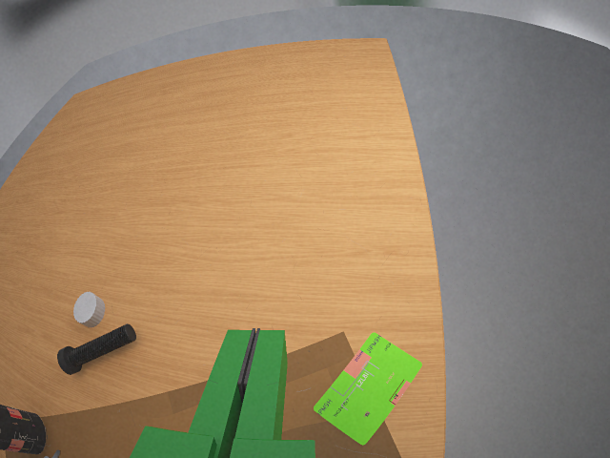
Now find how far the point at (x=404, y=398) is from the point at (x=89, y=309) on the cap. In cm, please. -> 33.9
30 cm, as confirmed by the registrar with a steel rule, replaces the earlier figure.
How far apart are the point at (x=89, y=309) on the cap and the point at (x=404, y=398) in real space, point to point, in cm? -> 30
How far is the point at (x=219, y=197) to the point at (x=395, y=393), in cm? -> 26.1
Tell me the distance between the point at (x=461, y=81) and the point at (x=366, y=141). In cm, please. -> 195.3
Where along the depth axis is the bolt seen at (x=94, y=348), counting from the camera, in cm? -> 22.5
